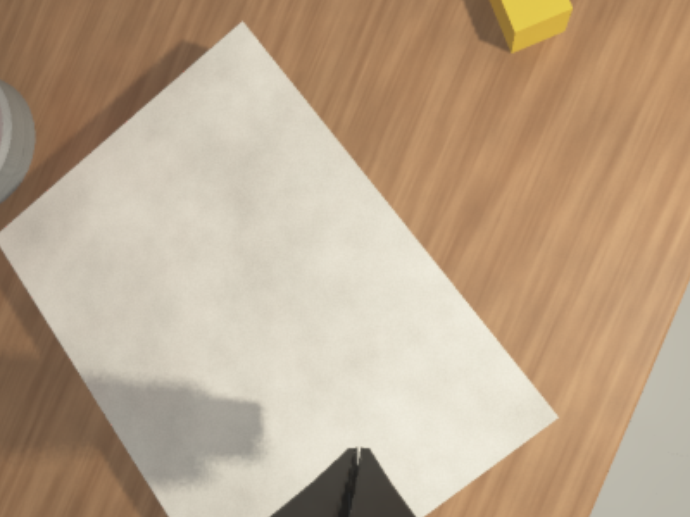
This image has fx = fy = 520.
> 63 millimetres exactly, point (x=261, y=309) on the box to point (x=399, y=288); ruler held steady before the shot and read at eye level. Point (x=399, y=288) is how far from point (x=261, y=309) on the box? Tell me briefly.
I'll go with the given 63 millimetres.
